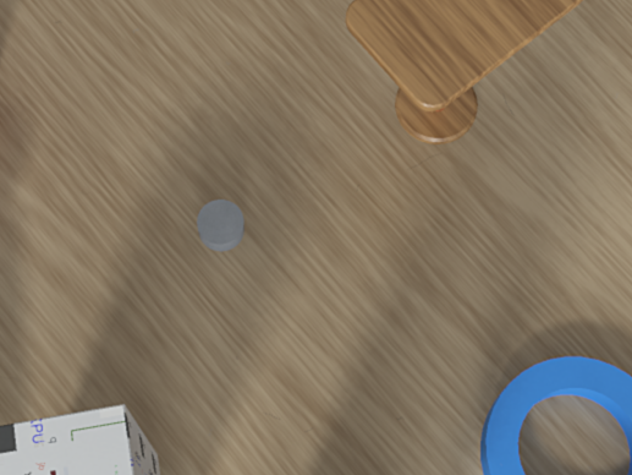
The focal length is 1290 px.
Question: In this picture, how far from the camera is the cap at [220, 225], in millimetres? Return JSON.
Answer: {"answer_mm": 844}

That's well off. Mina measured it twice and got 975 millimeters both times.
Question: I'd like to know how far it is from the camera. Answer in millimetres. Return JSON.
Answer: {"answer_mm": 975}

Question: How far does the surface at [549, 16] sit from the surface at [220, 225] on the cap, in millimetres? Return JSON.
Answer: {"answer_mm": 292}

